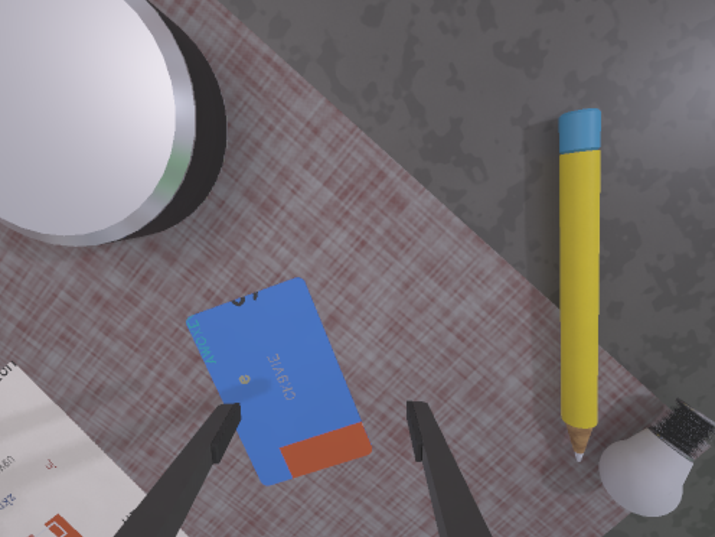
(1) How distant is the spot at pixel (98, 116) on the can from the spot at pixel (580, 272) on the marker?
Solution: Close to 16.7 cm.
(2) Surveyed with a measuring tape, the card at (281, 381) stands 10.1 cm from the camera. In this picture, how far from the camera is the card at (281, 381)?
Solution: That's 10.1 cm.
